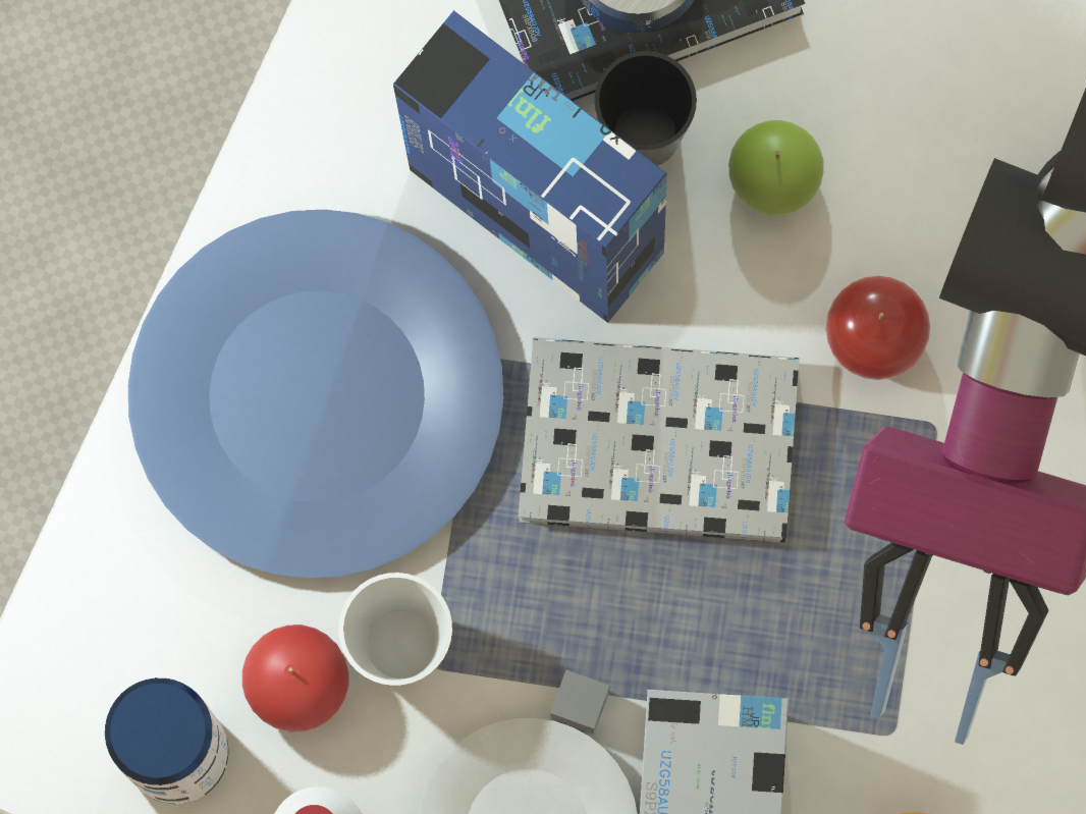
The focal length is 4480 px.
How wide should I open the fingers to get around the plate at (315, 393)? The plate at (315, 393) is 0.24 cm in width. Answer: I think there's been a mix-up: it looks like 0.24 meters, not 0.24 cm.
